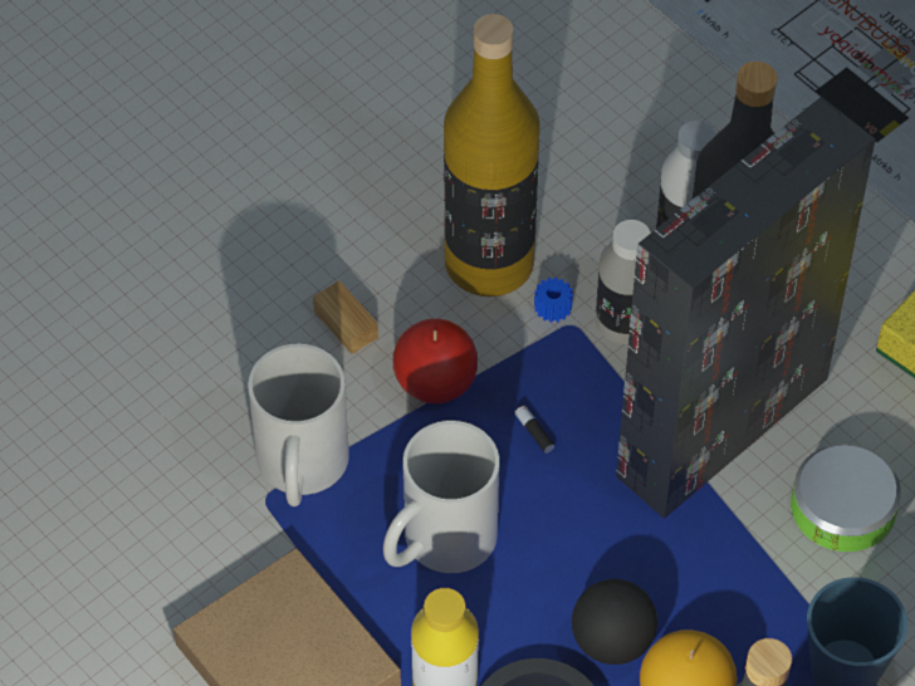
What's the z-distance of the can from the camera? About 2.32 m
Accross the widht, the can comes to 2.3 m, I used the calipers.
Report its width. Roughly 0.08 m. The 2.3 m figure must have the wrong number or unit.
